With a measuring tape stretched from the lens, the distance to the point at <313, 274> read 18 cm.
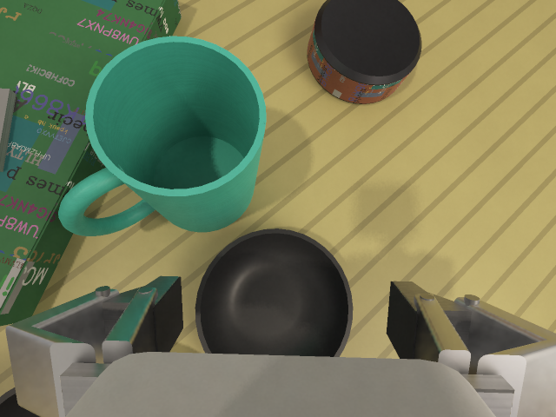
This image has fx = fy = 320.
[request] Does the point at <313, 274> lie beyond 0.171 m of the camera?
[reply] Yes.
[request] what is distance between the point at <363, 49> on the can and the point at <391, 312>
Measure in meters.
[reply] 0.157
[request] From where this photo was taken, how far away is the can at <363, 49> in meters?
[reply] 0.191
